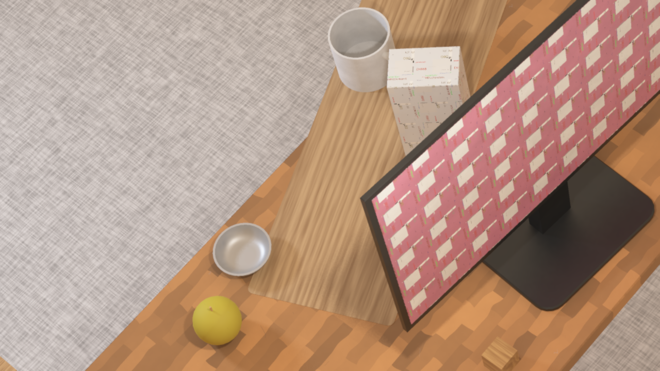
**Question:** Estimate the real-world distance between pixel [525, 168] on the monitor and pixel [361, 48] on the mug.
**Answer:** Somewhere around 48 centimetres.

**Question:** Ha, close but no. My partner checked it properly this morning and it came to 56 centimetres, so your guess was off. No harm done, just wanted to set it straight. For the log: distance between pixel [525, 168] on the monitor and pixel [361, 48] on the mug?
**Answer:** The answer is 56 centimetres.

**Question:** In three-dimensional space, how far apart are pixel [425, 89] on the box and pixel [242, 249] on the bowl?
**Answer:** 41 centimetres

